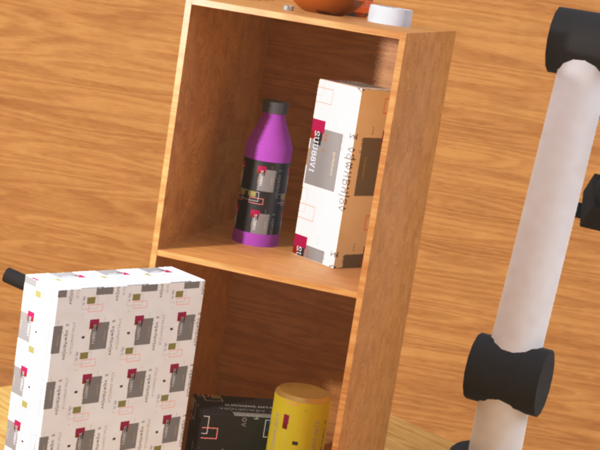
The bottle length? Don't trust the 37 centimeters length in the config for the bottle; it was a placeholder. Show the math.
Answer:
Depth ≈ 167.0 cm
Edges: (254, 245), (276, 100)
Size in the image = √((276 − 254)² + (245 − 100)²) = 147 px
Focal length ≈ 1460 px
Actual size = depth × size in the image ÷ focal length = 167.0 × 147 ÷ 1460 = 16.8 cm
